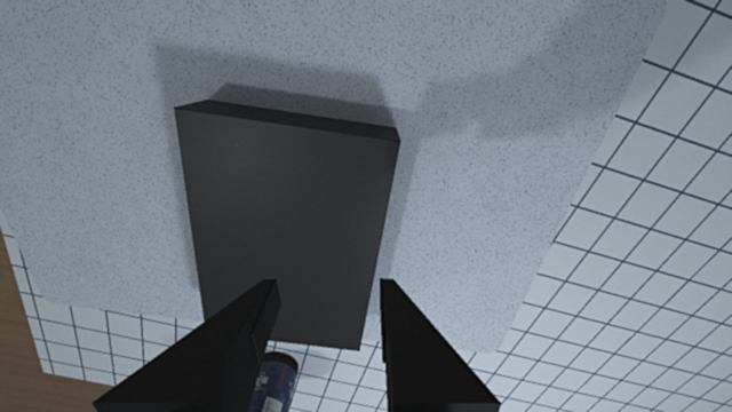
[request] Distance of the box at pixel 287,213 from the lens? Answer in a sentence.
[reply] It's about 26.2 centimeters away.
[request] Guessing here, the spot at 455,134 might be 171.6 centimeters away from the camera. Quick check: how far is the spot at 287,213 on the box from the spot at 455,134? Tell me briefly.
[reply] Roughly 17.2 centimeters in a straight line.
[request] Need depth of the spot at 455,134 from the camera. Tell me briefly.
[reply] Somewhere near 27.9 centimeters.
